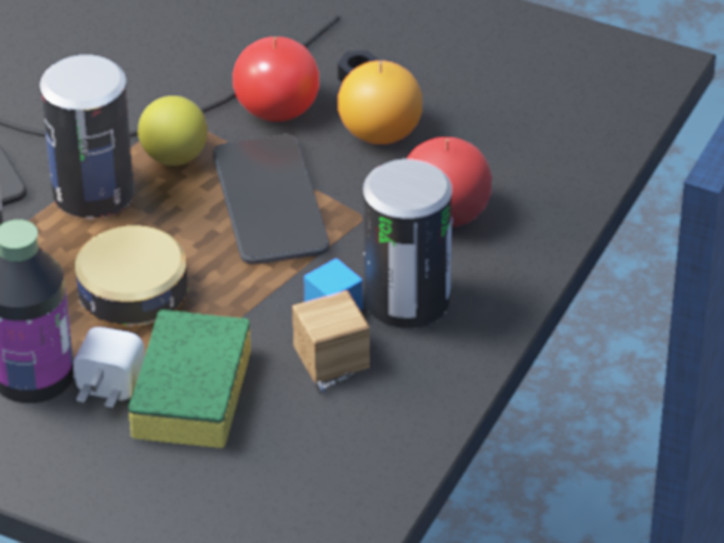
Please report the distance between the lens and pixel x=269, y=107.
It's 7.2 ft away.

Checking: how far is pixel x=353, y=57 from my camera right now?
It's 7.4 ft away.

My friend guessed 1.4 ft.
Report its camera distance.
Around 7.4 ft.

